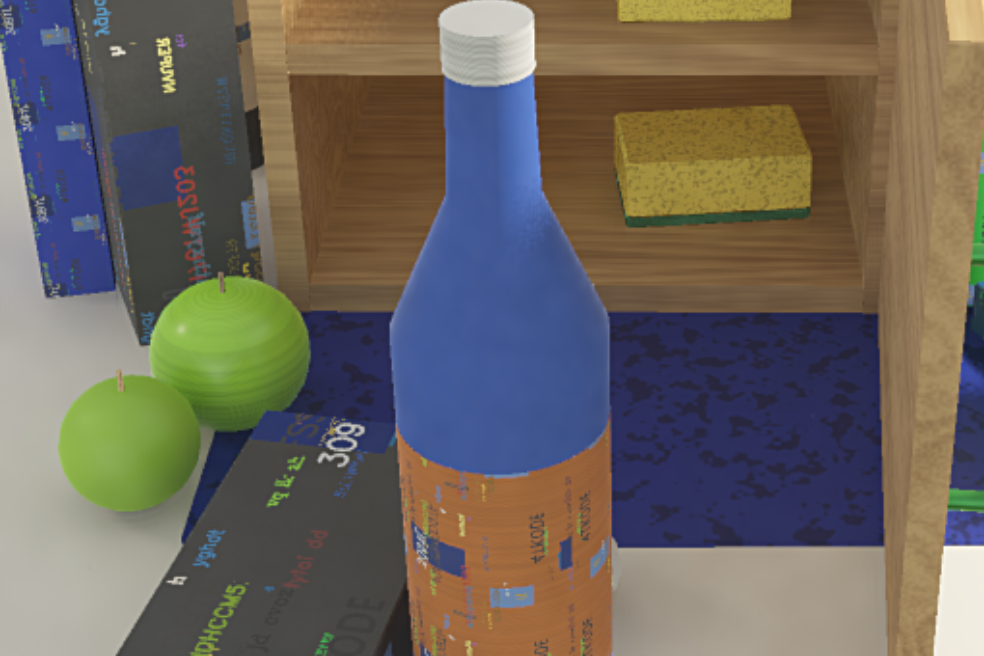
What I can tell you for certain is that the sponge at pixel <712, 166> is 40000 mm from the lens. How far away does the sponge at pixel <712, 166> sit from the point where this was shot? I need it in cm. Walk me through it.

40000 mm can't be right, so I'll go by the picture.
Real span ~ 10.8 cm
Opposite edges: (615, 171), (810, 161)
Apparent span = sqrt((810 - 615)**2 + (171 - 161)**2) = 195 px
Focal length ~ 1900 px
Distance = focal length * real span / apparent span = 1900 * 10.8 / 195 = 105.2 cm
